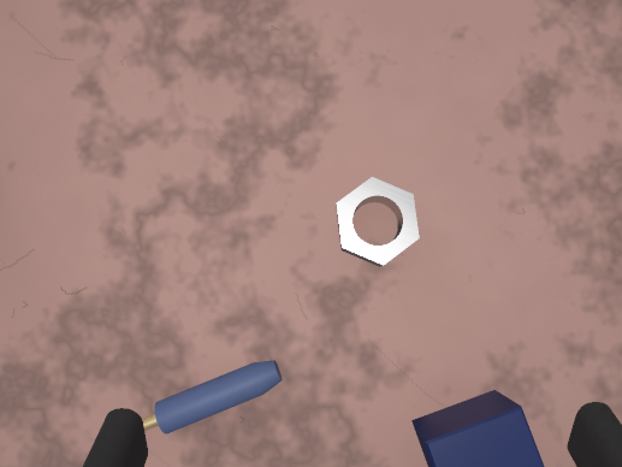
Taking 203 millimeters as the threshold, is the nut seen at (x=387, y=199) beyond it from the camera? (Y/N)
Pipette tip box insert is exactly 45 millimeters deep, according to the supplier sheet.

N.

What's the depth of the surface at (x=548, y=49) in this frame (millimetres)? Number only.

189

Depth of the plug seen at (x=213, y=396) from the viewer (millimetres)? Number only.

170

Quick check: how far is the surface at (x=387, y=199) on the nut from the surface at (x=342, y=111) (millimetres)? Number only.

39

